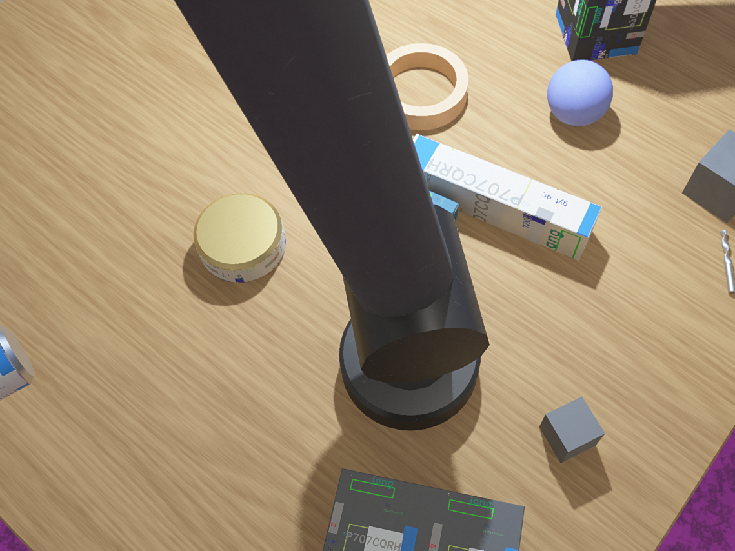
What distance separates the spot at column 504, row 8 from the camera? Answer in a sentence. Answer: The distance from the camera to the spot at column 504, row 8 is 931mm.
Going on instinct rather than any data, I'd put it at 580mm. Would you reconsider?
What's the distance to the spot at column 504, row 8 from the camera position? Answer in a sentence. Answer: The depth of the spot at column 504, row 8 is 931mm.
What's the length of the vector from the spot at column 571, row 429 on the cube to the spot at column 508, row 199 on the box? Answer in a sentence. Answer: Taking depth into account, the spot at column 571, row 429 on the cube and the spot at column 508, row 199 on the box are 224mm apart.
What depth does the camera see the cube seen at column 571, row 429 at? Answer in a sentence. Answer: The camera is separated from the cube seen at column 571, row 429 by 661mm.
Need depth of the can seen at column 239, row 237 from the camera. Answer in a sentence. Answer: The can seen at column 239, row 237 is at a depth of 760mm.
